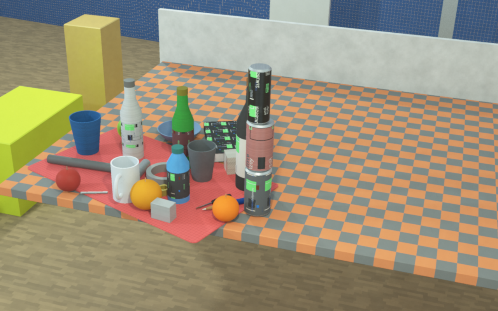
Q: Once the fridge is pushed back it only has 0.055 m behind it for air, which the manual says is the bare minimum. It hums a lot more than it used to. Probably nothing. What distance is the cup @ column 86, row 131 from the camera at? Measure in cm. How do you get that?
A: Real span: about 13.2 cm
Endpoints: (85, 110), (85, 155)
Span in pixels = 155 - 110 = 45 px
Focal length: about 680 px
Depth = focal length * real span / span in pixels = 680 * 13.2 / 45 = 199.5 cm
